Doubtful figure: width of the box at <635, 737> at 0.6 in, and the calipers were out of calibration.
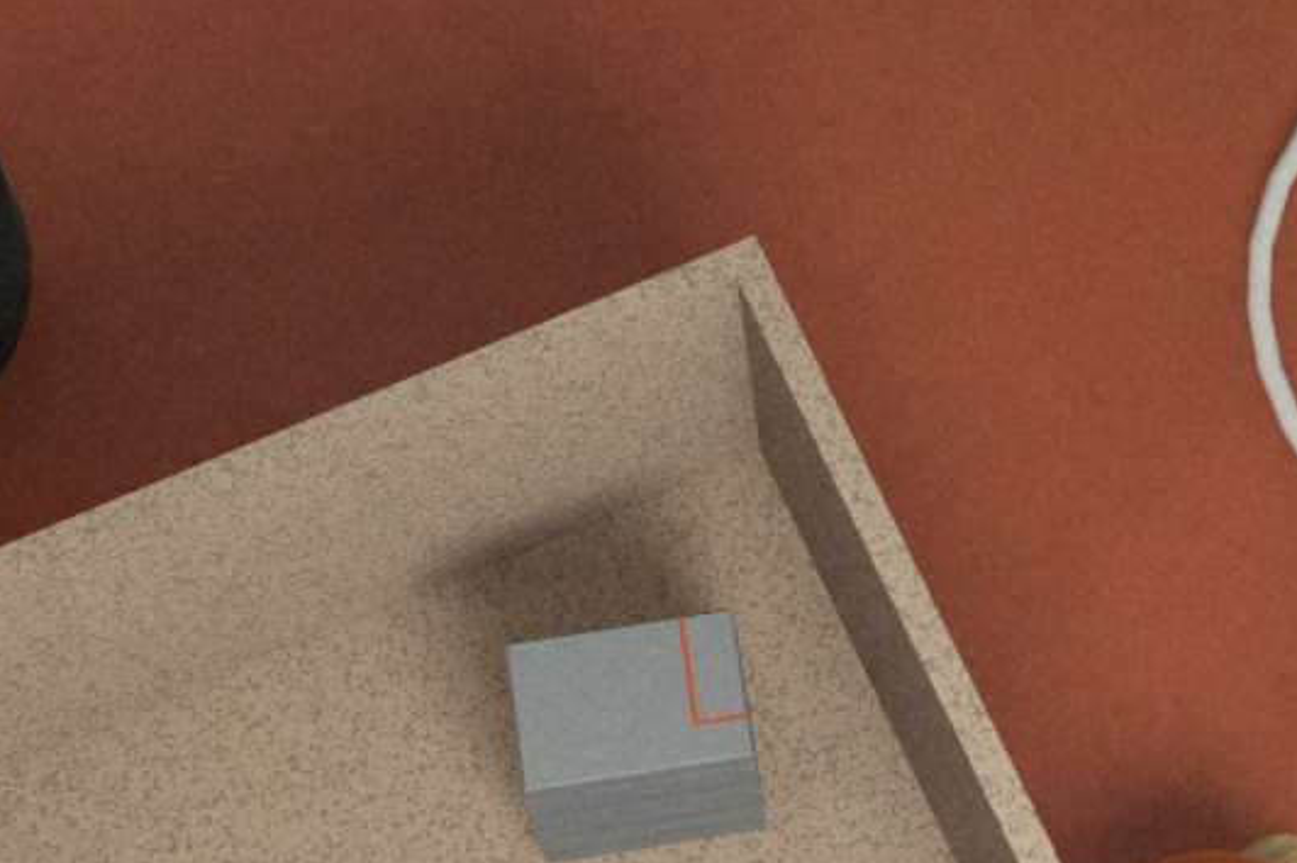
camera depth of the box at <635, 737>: 44.5 in
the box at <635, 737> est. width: 2.3 in
